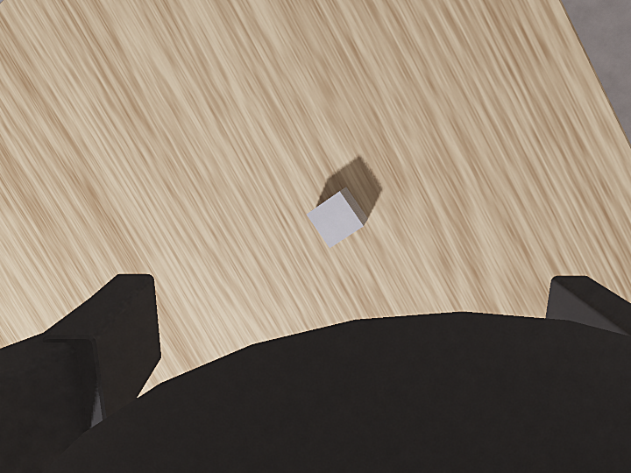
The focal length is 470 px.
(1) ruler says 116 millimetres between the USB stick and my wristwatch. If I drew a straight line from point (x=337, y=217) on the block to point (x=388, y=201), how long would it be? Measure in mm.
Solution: My estimate is 51 mm.
